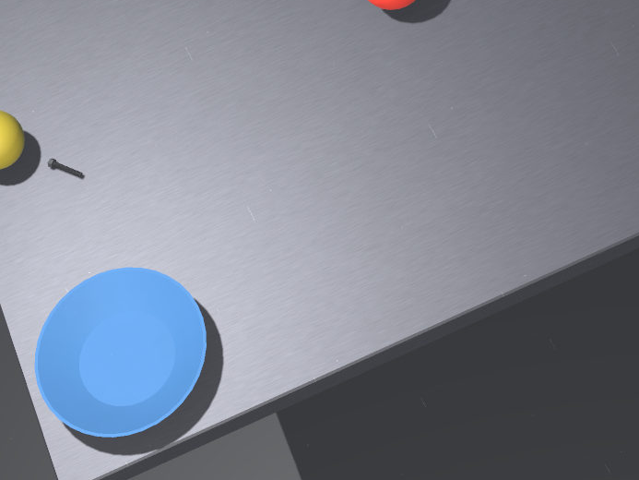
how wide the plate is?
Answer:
I'd estimate 0.5 feet.
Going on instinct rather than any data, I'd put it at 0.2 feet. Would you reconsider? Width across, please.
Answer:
Close to 0.5 feet.
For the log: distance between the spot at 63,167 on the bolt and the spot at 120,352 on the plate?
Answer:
Close to 0.7 feet.
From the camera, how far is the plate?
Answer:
Approximately 7.7 feet.
